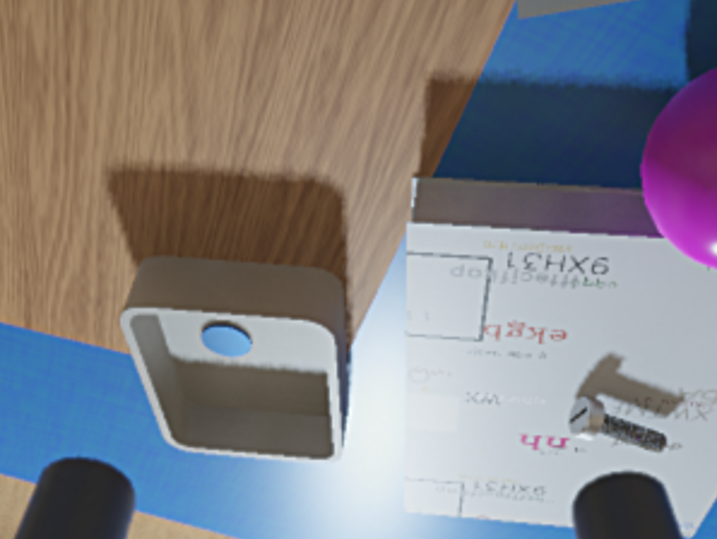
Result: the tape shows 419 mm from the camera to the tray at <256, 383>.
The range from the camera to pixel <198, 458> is 490 mm.
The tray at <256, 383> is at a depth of 419 mm.
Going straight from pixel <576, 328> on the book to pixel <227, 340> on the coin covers 154 mm.
